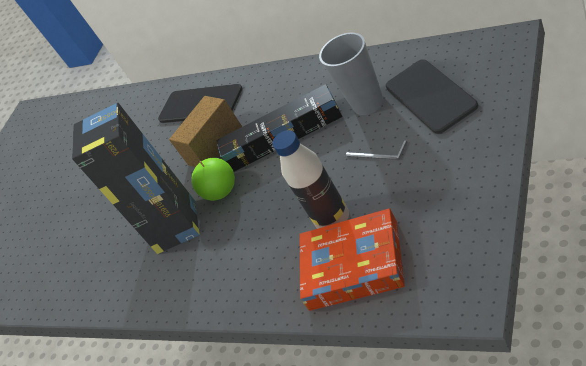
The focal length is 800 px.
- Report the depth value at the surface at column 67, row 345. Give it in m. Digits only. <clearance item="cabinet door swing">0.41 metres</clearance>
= 2.025
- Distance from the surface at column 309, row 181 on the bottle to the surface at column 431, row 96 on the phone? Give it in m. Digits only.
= 0.251
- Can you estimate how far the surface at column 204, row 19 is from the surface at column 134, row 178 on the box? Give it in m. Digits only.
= 0.755
